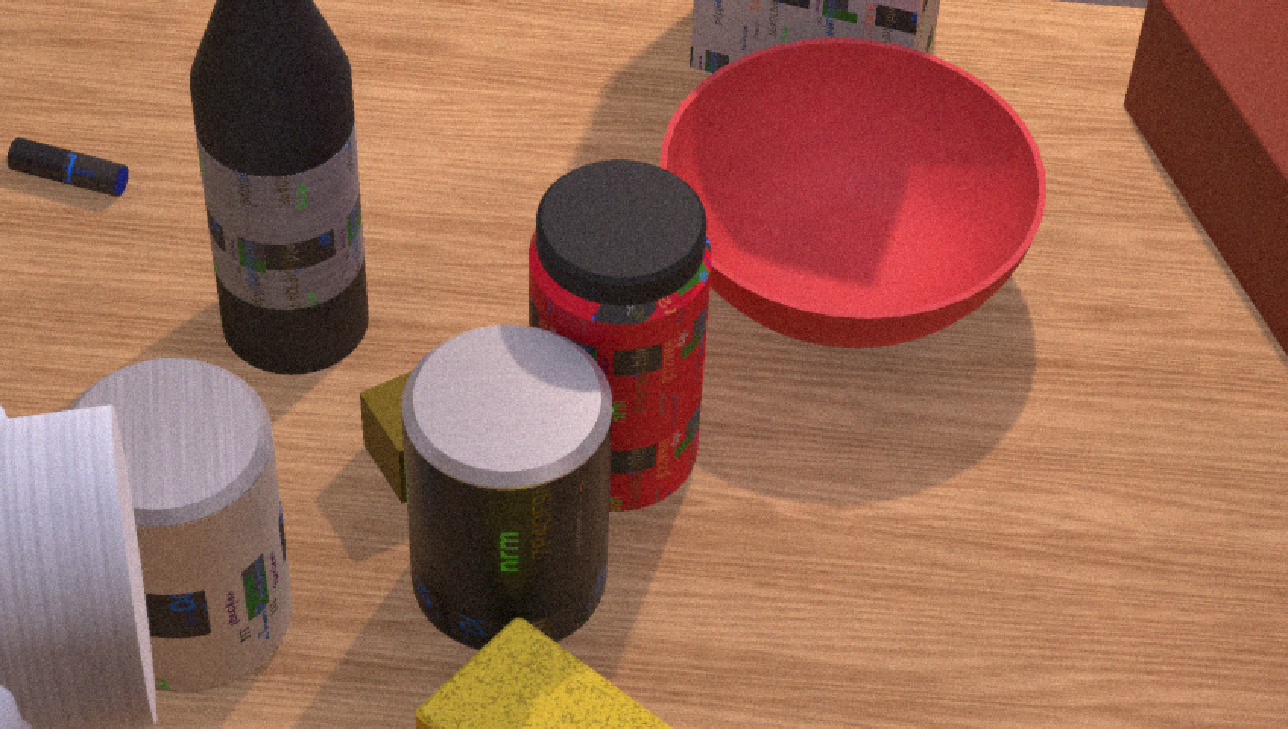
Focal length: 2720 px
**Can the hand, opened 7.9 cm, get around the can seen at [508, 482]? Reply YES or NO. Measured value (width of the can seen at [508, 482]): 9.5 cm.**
NO

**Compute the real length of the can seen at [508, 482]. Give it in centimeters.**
It's 14.6 cm long.

